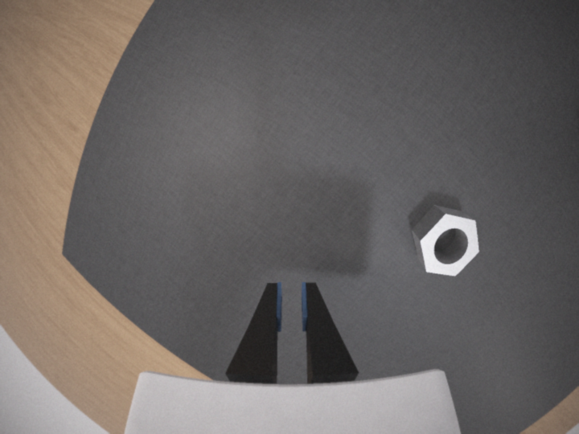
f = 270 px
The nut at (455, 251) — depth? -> 15.6 centimetres
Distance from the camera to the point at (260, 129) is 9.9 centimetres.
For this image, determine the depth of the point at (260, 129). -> 9.9 centimetres
